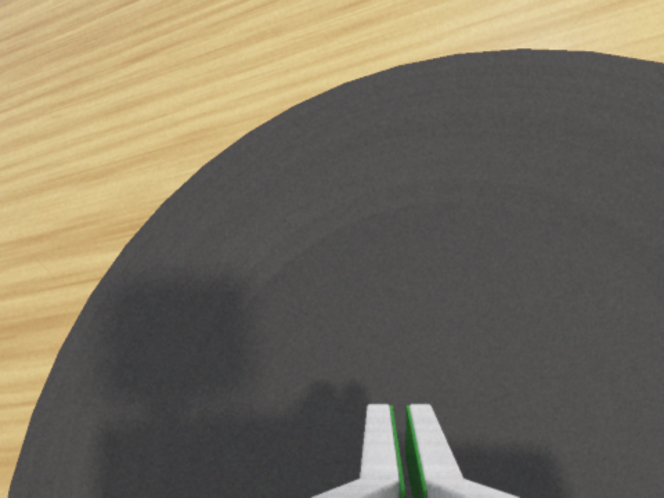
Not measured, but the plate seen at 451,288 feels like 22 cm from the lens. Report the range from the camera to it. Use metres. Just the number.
0.157
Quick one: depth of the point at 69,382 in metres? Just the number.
0.178
